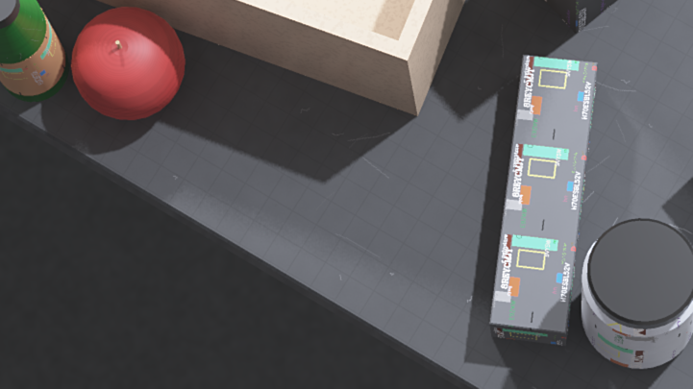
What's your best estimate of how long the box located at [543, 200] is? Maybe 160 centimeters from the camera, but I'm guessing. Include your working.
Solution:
Distance ≈ 170.7 cm
Edges: (527, 340), (559, 58)
Apparent size = √((559 − 527)² + (340 − 58)²) = 284 px
Focal length ≈ 2700 px
Real size = distance × apparent size ÷ focal length = 170.7 × 284 ÷ 2700 = 18.0 cm
